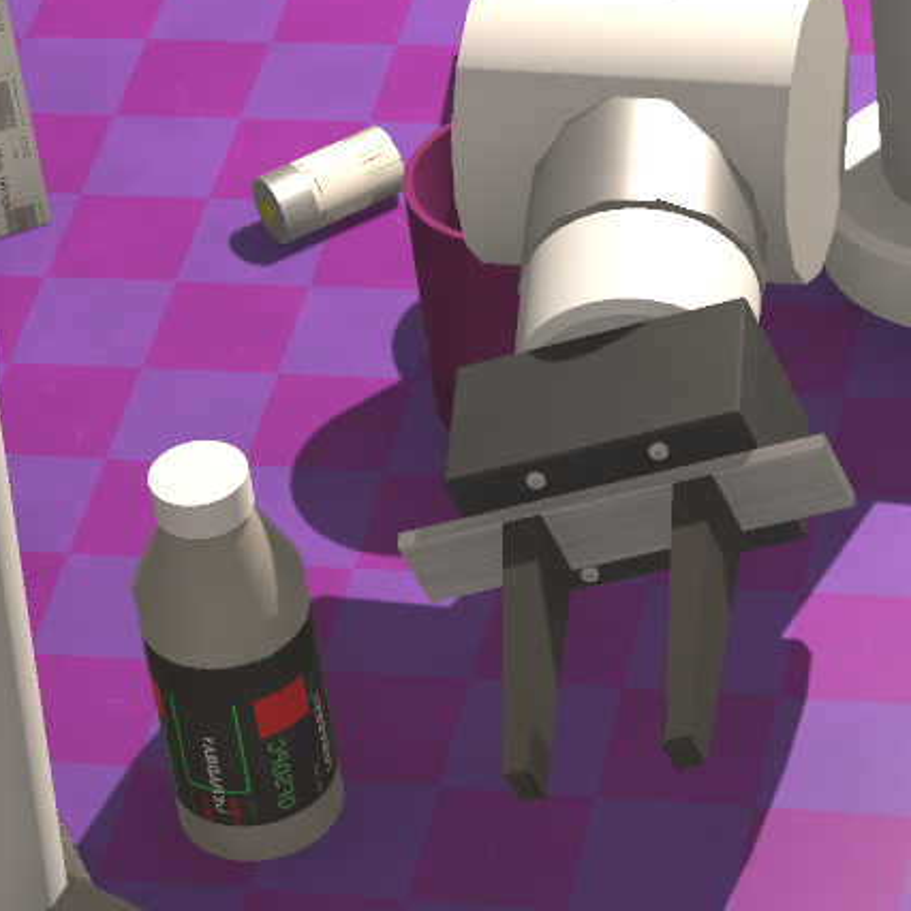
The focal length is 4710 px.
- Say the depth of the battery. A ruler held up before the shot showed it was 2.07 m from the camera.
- Depth: 2.07 m.
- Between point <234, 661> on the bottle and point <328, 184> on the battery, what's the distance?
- 0.4 m
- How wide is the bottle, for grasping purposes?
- 0.06 m wide.
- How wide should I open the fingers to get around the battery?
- 0.03 m
